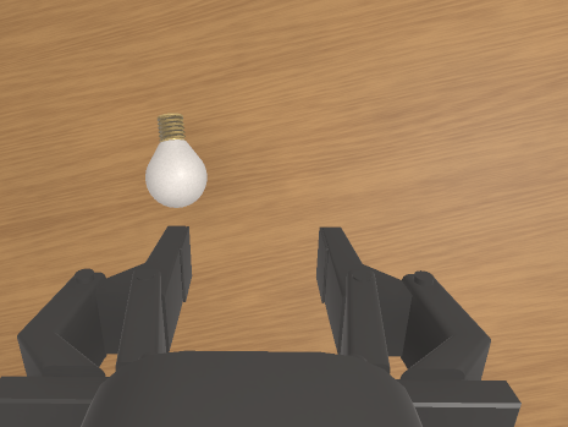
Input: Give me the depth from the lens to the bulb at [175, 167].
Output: The bulb at [175, 167] has a depth from the camera of 17.3 cm.
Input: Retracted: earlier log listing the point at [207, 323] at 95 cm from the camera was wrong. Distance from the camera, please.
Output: The z-distance from the camera to the point at [207, 323] is 19.7 cm.
